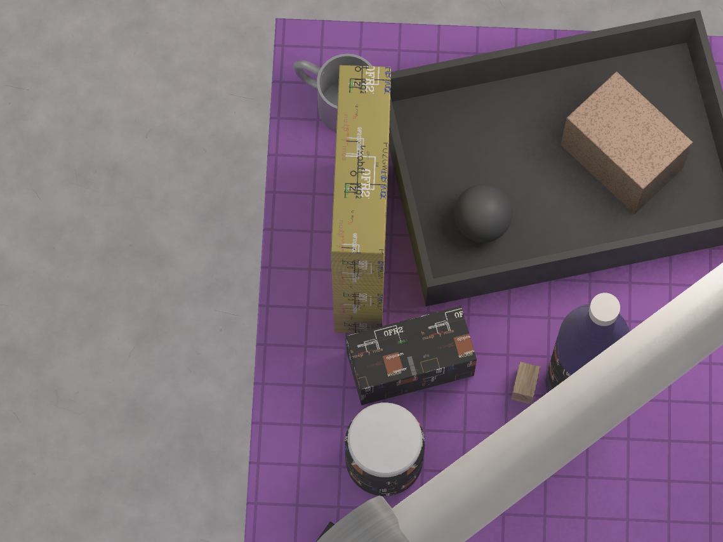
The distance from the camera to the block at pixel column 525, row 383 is 2.62 m.
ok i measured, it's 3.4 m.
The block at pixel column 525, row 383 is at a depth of 3.4 m.
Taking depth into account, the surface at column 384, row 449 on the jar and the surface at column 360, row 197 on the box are 0.38 m apart.
